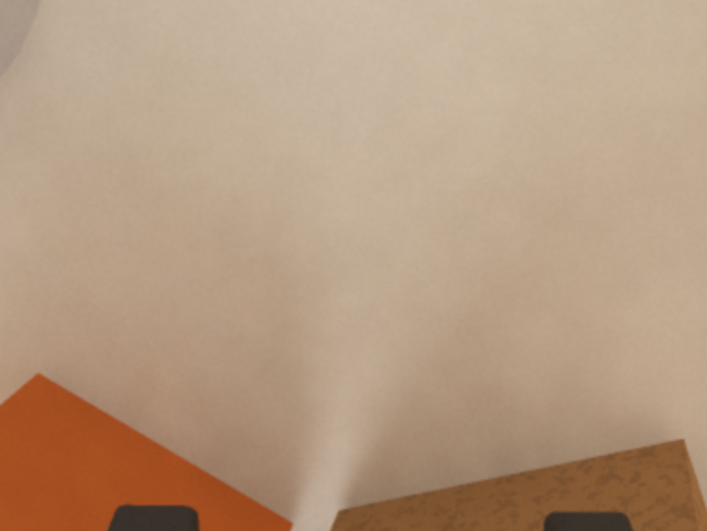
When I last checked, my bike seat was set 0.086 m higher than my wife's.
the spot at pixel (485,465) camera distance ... 0.137 m
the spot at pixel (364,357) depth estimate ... 0.135 m
